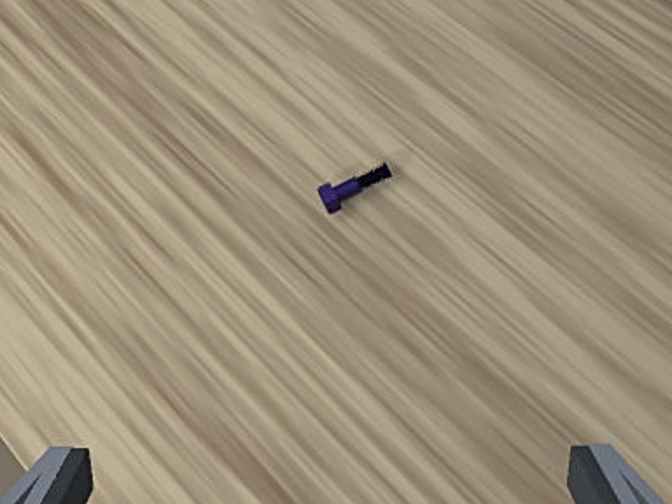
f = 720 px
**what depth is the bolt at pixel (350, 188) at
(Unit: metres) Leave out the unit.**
0.314

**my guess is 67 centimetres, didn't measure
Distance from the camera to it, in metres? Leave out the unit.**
0.314

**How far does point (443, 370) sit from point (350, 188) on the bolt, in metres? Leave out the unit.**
0.086

